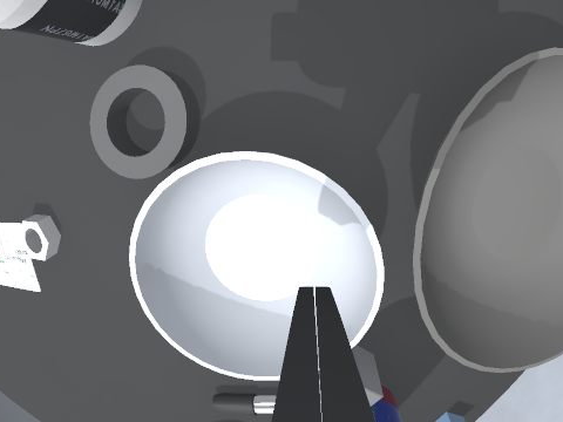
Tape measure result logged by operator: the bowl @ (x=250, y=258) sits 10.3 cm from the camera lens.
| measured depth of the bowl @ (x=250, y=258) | 10.3 cm |
